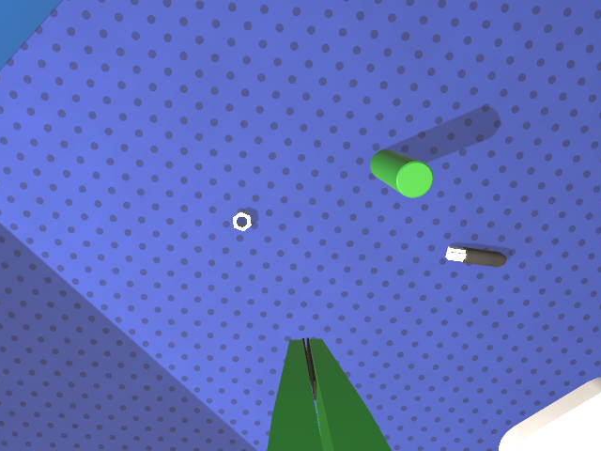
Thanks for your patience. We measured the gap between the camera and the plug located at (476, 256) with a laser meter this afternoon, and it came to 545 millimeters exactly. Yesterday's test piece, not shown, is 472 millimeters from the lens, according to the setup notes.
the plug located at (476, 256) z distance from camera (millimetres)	545
